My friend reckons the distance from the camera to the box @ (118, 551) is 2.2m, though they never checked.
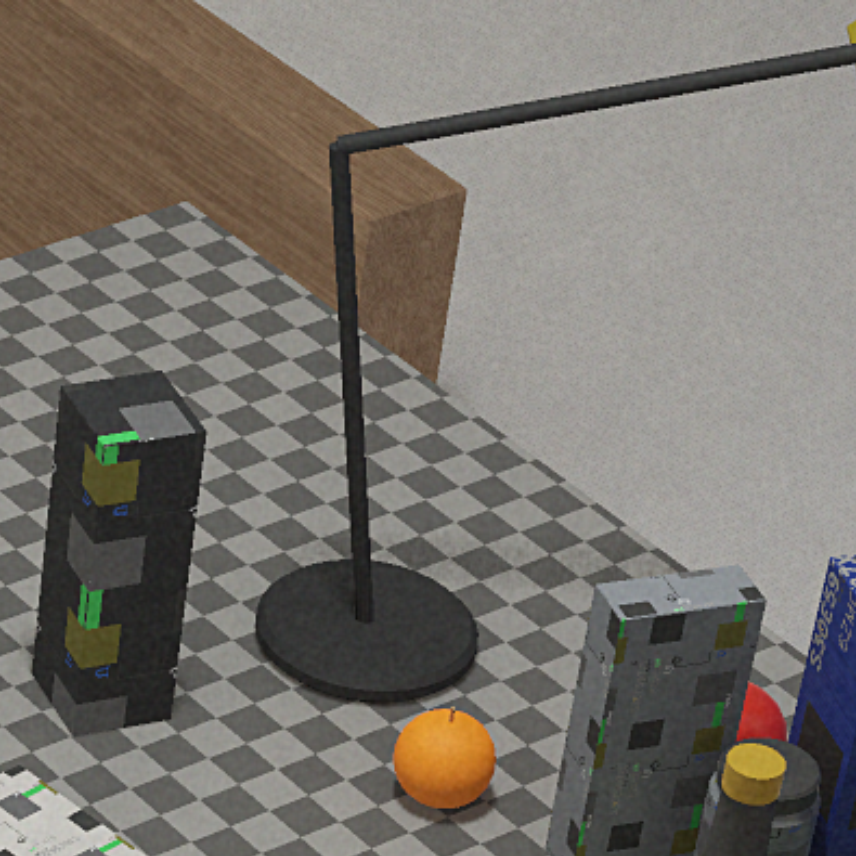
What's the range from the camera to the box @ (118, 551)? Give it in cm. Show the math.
Physical span ≈ 22.7 cm
Endpoints: (101, 732), (136, 376)
Span in pixels = √((136 - 101)² + (732 - 376)²) = 358 px
Focal length ≈ 4660 px
Depth = focal length × physical span / span in pixels = 4660 × 22.7 / 358 = 295.5 cm
